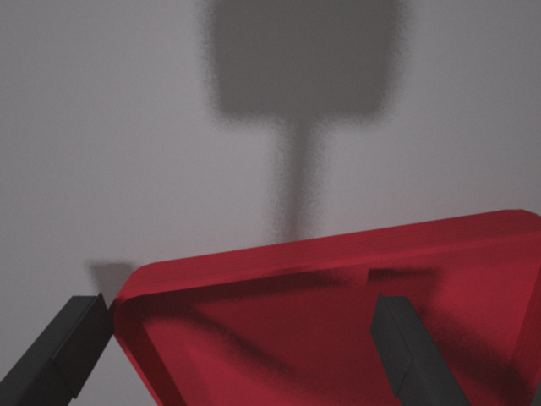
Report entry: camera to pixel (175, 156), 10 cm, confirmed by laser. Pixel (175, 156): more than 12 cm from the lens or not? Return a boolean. False
